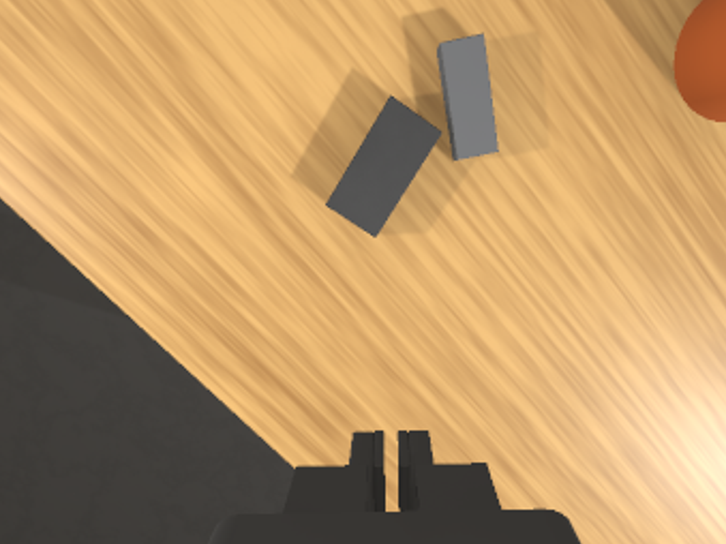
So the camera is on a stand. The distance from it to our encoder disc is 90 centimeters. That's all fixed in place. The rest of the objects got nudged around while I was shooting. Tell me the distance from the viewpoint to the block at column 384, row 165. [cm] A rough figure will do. About 35 centimeters.
